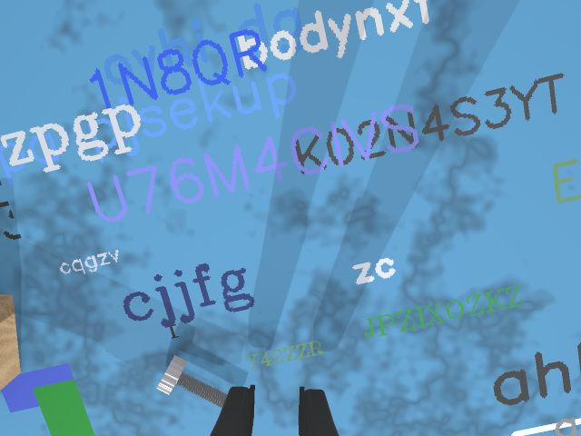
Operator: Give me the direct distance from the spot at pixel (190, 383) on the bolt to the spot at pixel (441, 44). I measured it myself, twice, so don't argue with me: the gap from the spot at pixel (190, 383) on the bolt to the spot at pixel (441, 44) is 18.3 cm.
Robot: 18.3 cm
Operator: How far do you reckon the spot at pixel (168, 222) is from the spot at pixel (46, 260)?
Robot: ~5.9 cm
